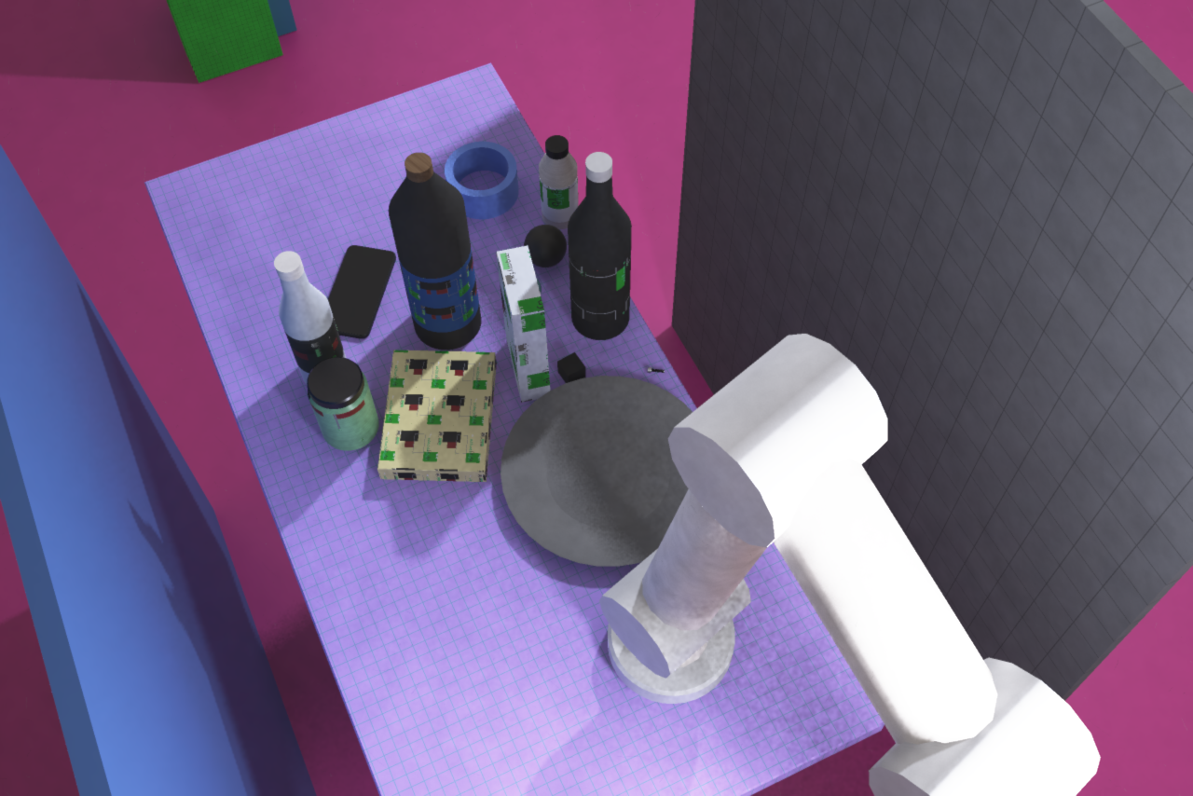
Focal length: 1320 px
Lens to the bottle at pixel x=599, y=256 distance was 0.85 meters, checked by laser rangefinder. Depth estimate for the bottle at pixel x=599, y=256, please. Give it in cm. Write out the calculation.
Depth = 85.0 cm, as given
No estimate is needed, so the answer is 85.0 cm.
